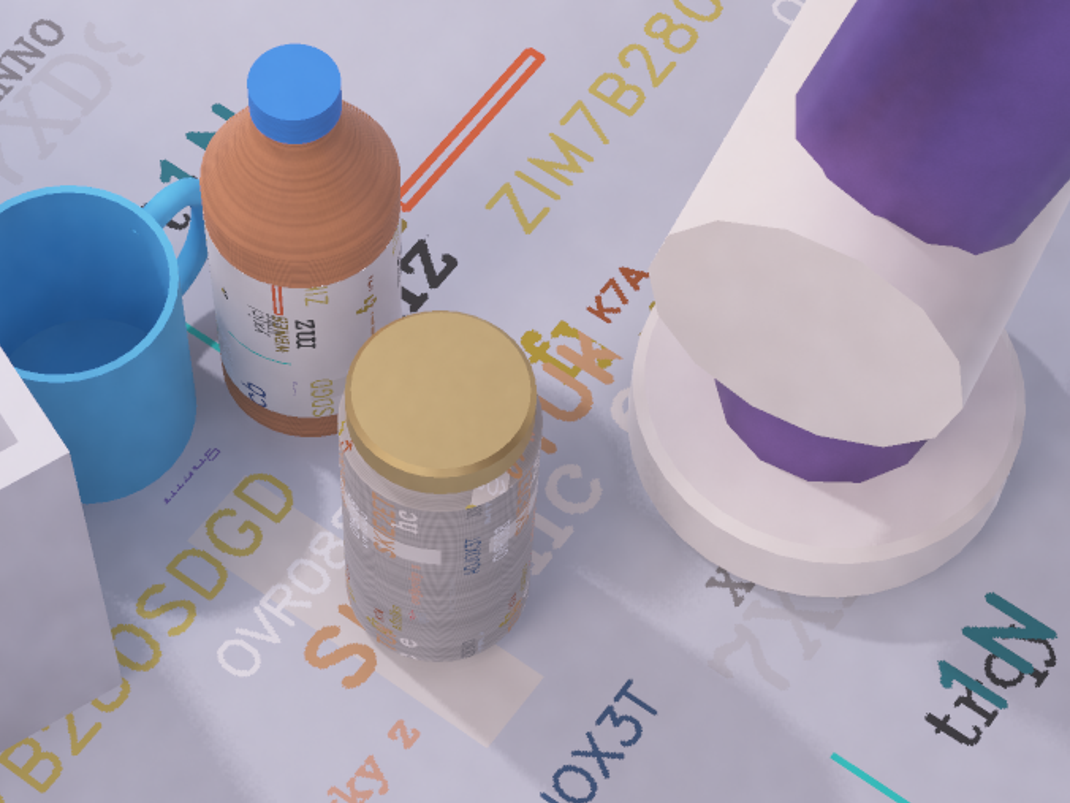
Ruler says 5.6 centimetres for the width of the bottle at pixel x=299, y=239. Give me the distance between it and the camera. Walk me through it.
Physical size = 5.6 cm (given)
Edge pixels: (205, 242), (399, 239)
Size in pixels = √((399 - 205)² + (242 - 239)²) = 194 px
Focal length ≈ 2770 px
Distance = focal length · physical size / size in pixels = 2770 · 5.6 / 194 = 80.0 cm
